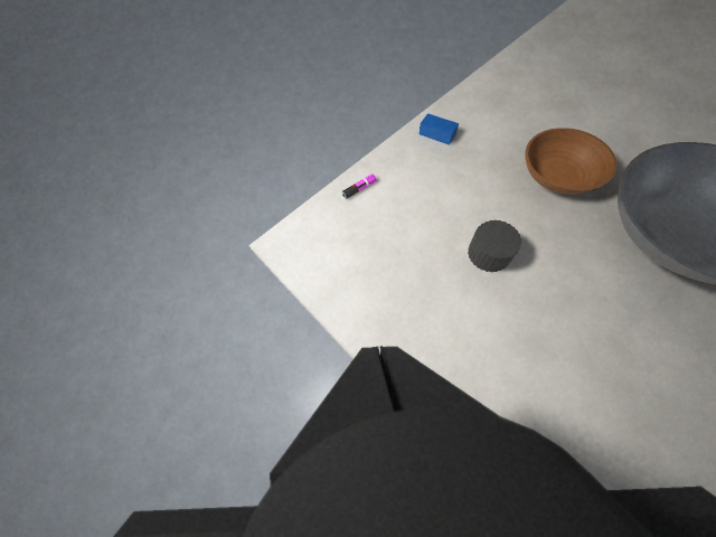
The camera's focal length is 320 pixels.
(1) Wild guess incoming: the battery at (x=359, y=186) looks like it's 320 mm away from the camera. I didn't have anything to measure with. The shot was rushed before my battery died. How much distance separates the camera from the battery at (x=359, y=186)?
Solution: 373 mm.
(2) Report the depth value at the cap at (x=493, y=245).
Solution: 300 mm.
